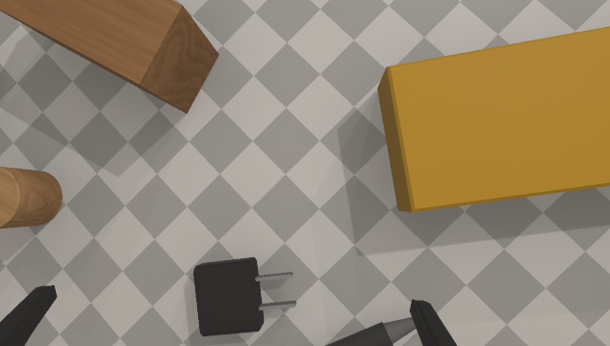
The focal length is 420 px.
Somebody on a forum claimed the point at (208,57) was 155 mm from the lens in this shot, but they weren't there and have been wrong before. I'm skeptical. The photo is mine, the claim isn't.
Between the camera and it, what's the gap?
197 mm

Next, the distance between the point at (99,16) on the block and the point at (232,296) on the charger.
126 mm

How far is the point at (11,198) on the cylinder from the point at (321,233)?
140 mm

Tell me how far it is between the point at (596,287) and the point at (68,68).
268 mm

